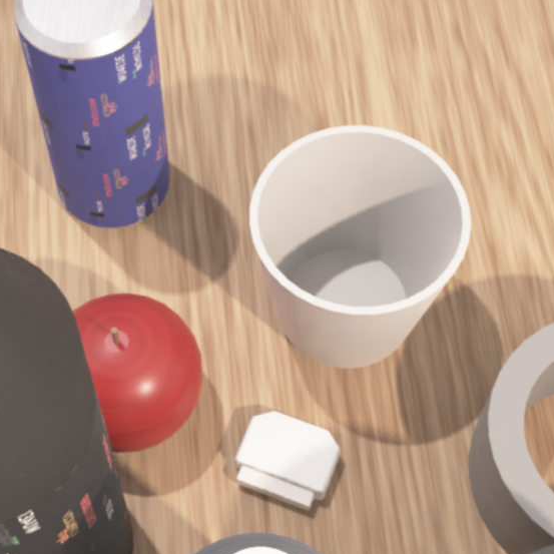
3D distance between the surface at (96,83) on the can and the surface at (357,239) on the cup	14.8 centimeters.
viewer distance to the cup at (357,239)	56 centimeters.
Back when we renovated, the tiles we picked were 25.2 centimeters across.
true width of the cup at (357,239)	8.4 centimeters.
